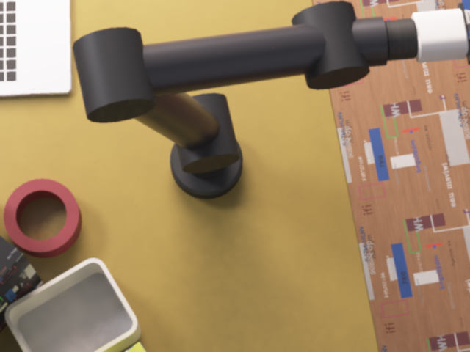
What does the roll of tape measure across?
0.4 ft
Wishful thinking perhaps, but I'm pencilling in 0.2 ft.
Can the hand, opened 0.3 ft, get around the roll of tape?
no
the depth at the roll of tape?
7.6 ft
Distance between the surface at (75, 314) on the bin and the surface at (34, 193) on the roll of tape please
0.6 ft
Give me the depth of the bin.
7.5 ft
